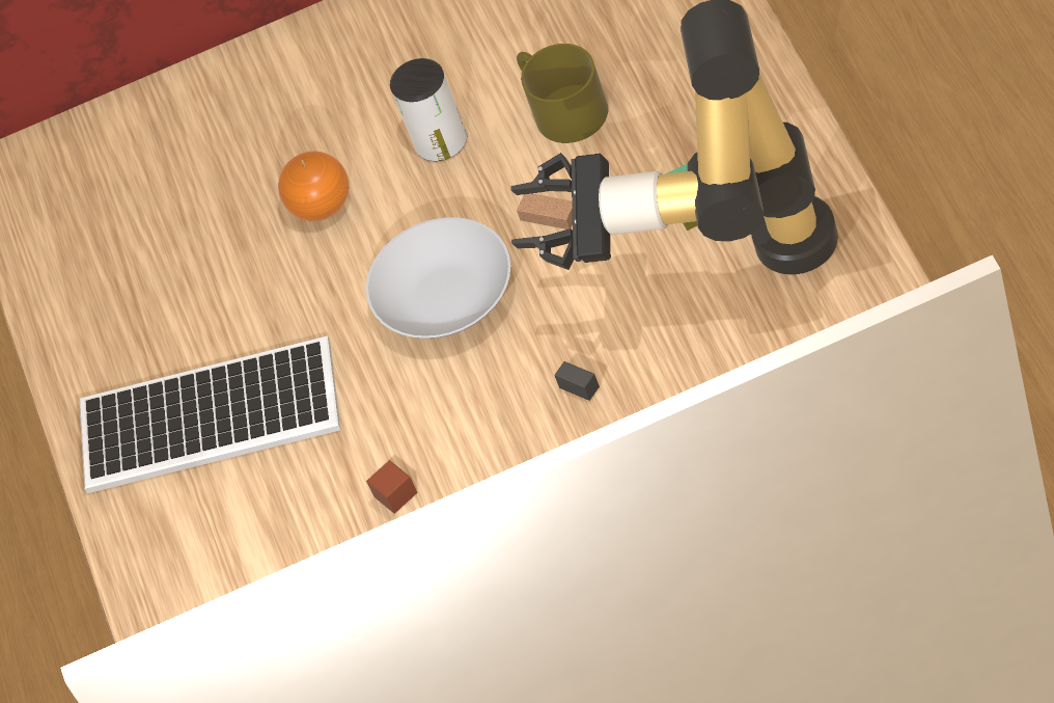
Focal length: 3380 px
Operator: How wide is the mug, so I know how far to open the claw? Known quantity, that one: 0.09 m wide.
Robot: 0.09 m.
